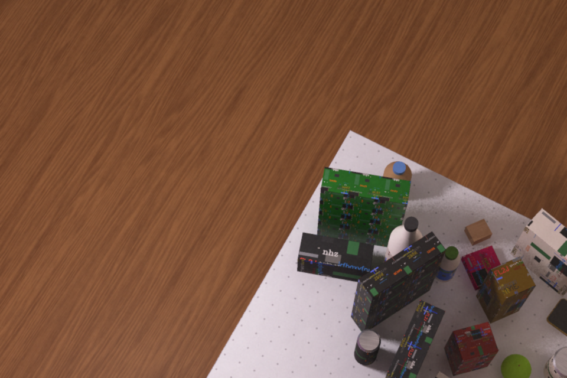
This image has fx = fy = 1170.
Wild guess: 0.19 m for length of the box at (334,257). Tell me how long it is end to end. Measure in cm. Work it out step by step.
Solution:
Distance from the camera ≈ 271.4 cm
Edge pixels: (298, 251), (370, 264)
Span in pixels = sqrt((370 - 298)^2 + (264 - 251)^2) = 73 px
Real span = distance from the camera * span in pixels / focal length = 271.4 * 73 / 1170 = 16.9 cm
